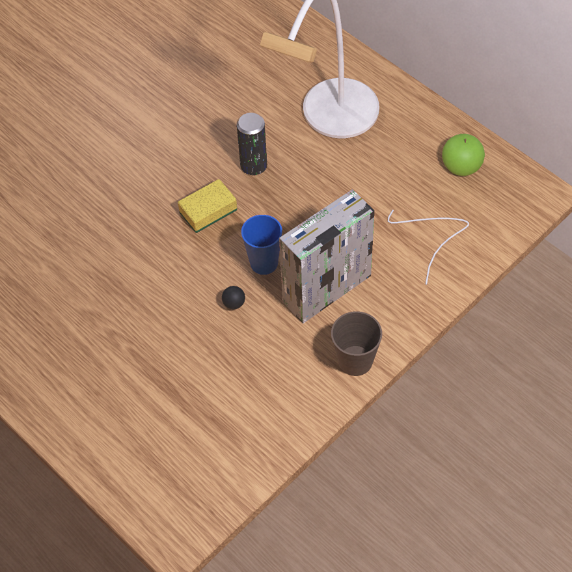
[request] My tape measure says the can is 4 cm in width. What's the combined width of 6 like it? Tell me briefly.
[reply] That comes to 24 cm.
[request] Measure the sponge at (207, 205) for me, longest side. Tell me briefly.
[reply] The overall length of the sponge at (207, 205) works out to 8 cm.
